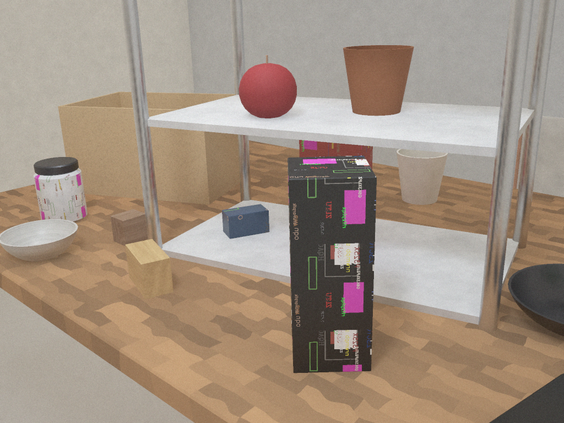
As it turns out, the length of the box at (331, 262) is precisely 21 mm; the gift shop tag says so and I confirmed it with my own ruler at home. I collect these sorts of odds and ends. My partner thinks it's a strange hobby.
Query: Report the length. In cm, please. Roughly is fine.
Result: It looks closer to 21 cm, so I'd double-check that 21 mm.
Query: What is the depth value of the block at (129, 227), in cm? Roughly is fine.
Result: Roughly 86 cm
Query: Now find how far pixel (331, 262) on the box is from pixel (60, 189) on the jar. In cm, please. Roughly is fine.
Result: Roughly 59 cm
